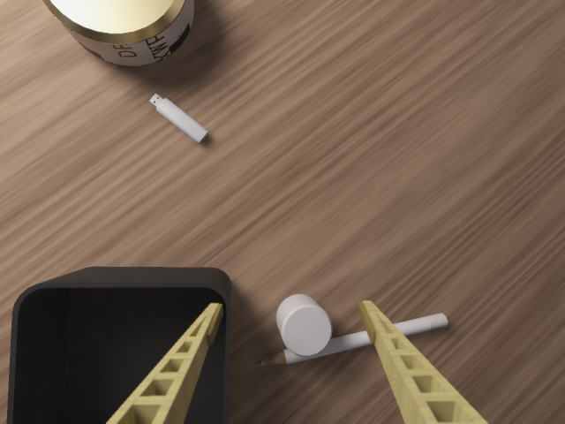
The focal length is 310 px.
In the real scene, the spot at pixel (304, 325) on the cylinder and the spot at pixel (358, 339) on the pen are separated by 53 mm, point to point.
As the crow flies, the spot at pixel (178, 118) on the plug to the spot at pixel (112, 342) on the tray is 155 mm.
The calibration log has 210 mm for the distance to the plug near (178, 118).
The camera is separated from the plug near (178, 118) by 210 mm.
